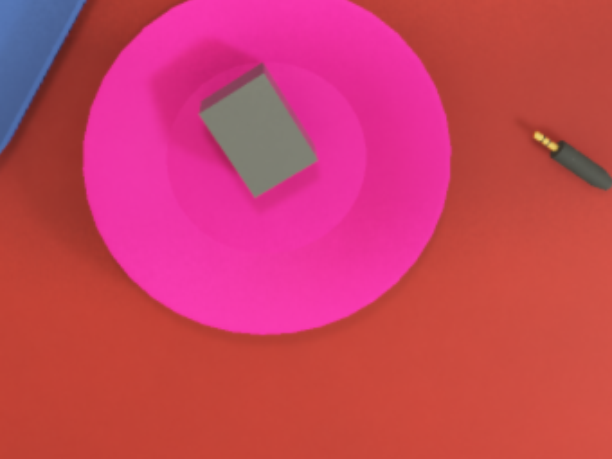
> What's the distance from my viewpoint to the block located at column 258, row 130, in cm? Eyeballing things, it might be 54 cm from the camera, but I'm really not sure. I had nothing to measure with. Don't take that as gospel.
41.2 centimetres
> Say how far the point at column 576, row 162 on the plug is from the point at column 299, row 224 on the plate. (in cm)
13.2 centimetres
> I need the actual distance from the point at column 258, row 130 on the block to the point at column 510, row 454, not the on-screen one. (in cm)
24.1 centimetres
